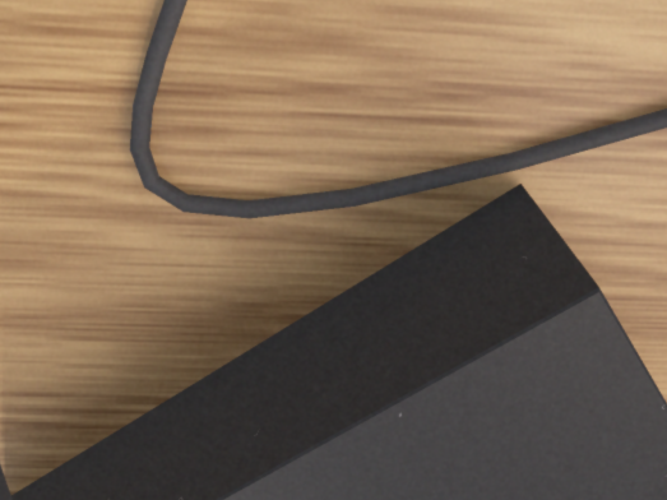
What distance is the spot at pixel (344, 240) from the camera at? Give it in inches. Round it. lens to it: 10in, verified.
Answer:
10in
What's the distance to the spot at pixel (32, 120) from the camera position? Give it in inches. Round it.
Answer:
9in
